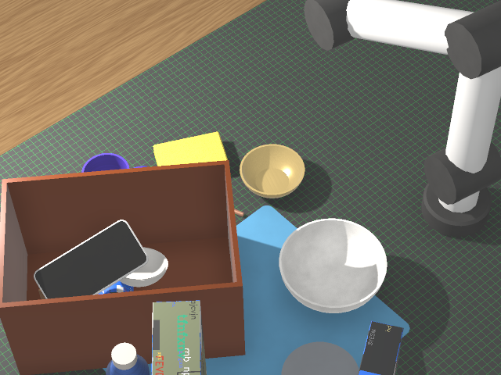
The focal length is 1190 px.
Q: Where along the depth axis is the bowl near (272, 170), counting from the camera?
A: about 1.78 m
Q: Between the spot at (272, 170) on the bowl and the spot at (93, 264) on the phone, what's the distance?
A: about 0.35 m
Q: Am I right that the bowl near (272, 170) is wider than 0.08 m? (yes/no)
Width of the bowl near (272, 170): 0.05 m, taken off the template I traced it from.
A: no
